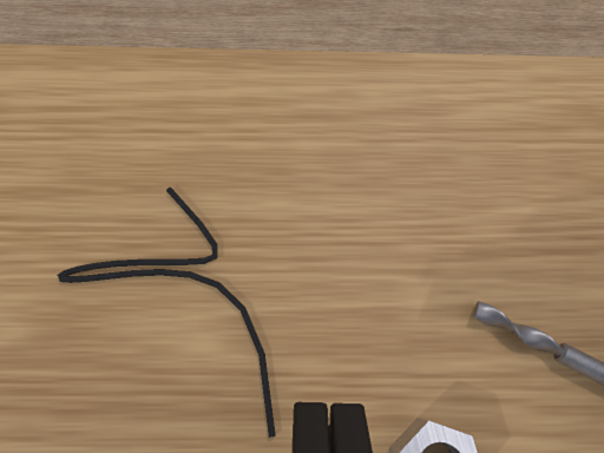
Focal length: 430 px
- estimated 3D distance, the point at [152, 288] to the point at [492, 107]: 22cm
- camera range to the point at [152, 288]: 21cm
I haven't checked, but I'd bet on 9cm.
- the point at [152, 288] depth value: 21cm
